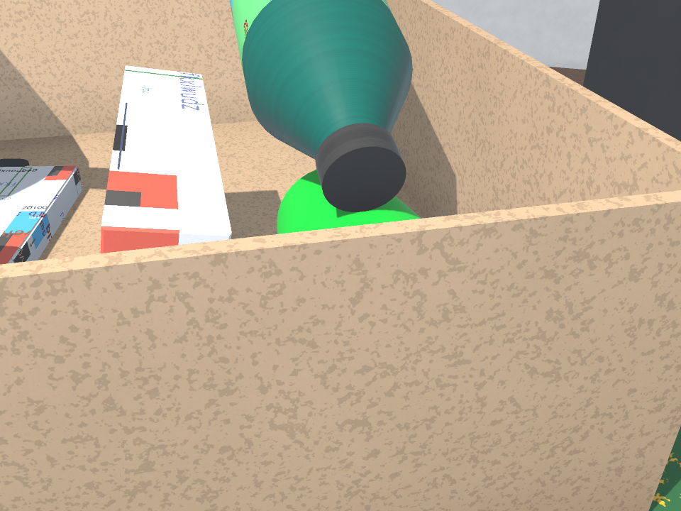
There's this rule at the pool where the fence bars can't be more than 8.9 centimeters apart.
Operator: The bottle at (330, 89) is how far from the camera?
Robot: 23.8 centimeters
